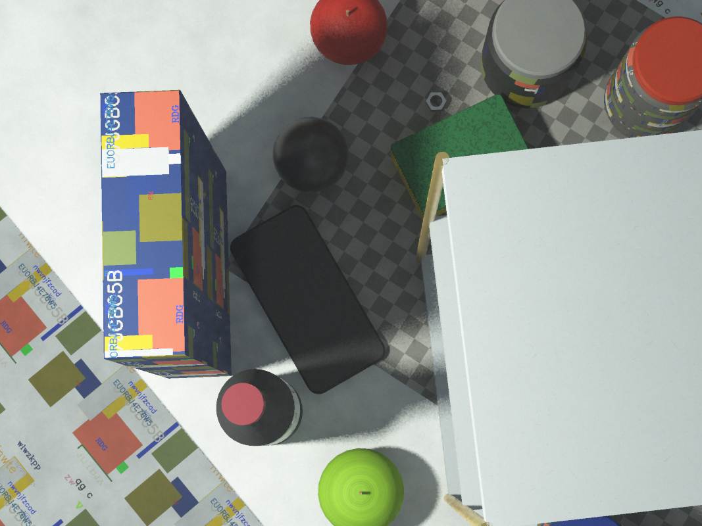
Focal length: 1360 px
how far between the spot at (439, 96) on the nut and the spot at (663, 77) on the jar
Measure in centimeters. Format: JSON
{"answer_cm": 22.1}
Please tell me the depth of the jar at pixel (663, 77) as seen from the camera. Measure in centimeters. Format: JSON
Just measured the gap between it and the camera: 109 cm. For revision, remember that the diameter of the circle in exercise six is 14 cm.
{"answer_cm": 109}
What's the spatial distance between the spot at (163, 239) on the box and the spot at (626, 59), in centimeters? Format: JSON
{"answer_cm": 43}
